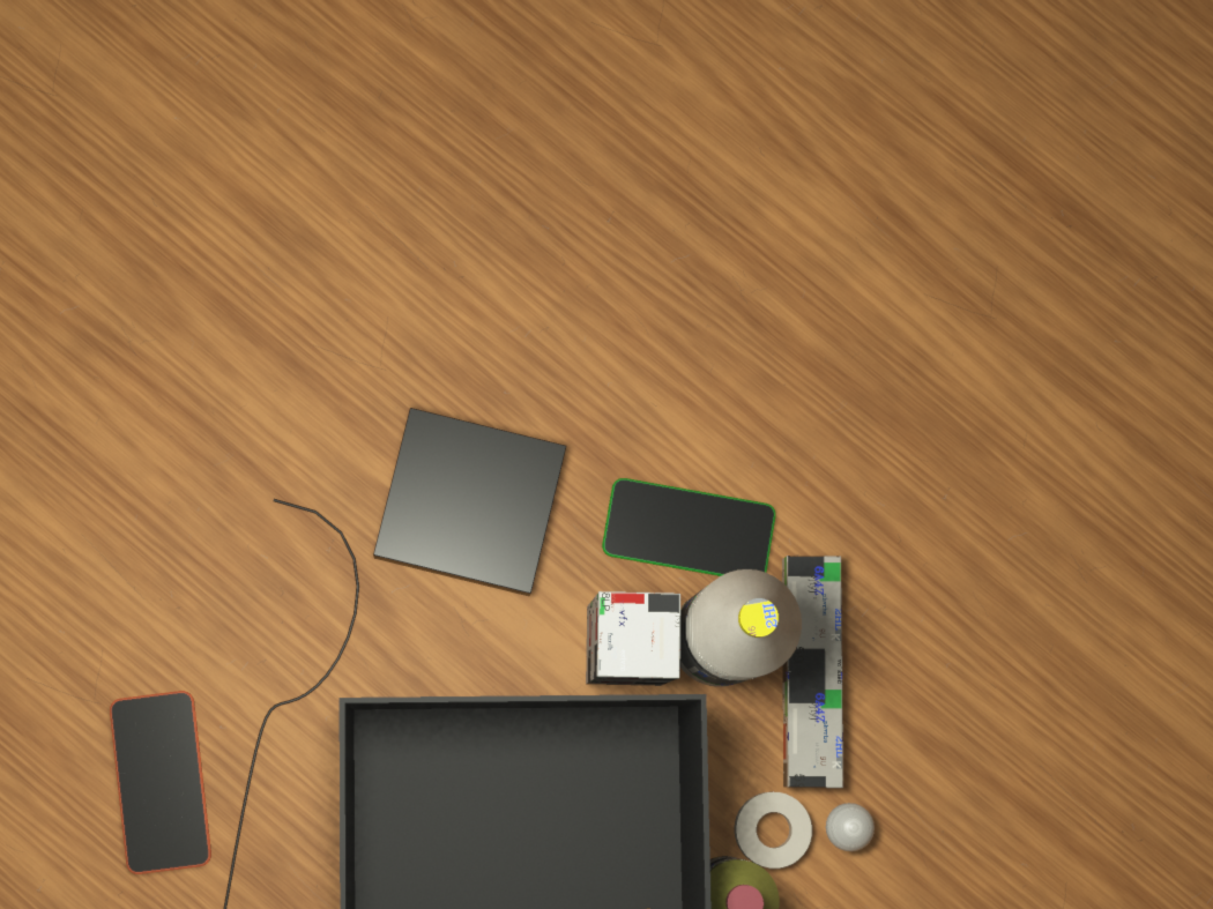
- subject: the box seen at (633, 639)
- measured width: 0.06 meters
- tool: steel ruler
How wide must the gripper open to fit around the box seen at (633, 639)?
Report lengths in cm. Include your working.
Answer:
Actual span = 6.0 cm (as stated)
So the width is 6.0 cm.
